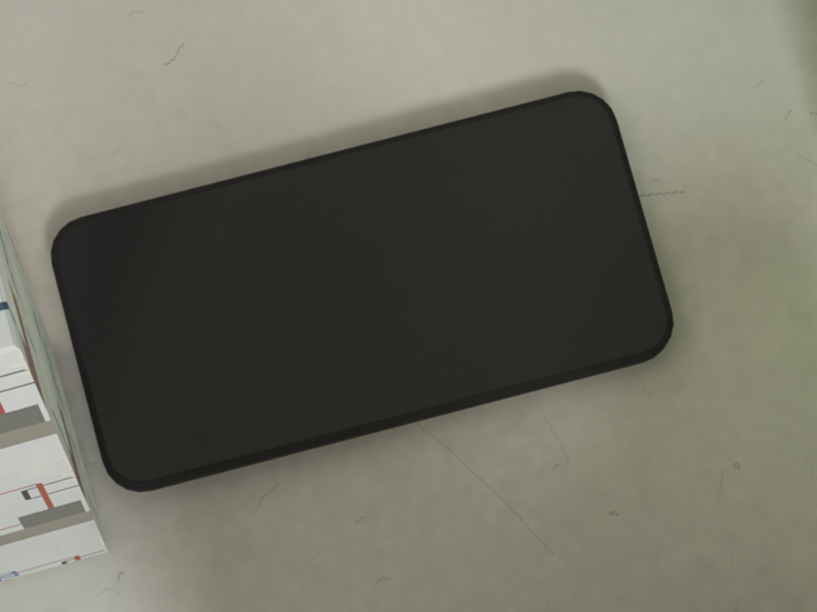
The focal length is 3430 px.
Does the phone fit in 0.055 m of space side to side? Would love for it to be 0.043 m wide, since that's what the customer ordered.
No.
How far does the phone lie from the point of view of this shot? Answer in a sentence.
Along the camera's viewing axis, the phone is 0.887 m out.
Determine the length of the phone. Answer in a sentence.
The span of the phone along its longest direction is 0.152 m.
